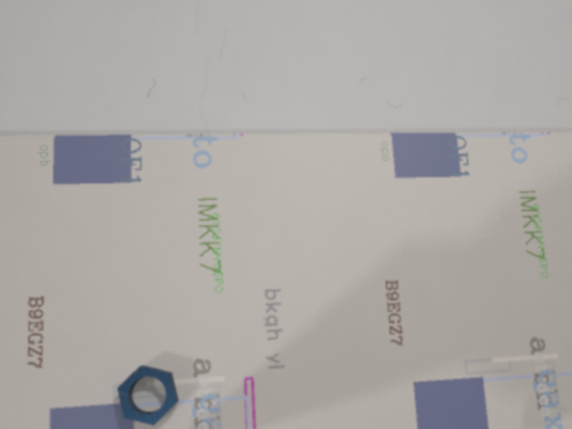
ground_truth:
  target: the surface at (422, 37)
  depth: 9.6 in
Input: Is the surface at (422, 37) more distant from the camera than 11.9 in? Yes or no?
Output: No
